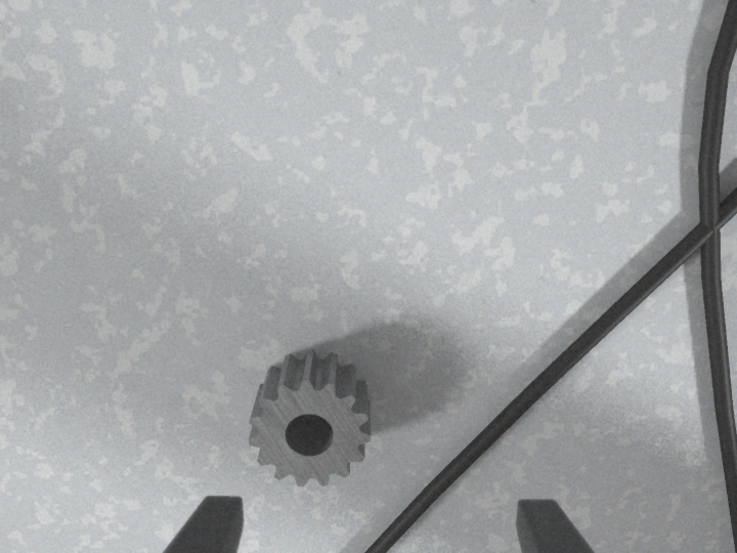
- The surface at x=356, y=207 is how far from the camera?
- It's 18.9 cm away.
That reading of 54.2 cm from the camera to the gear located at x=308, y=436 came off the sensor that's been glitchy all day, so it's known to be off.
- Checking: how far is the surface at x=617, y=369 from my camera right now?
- About 20.6 cm from the camera.
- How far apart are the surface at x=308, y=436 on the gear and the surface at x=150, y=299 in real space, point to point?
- Around 6.1 cm.
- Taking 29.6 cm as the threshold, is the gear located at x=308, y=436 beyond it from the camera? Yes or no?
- No.
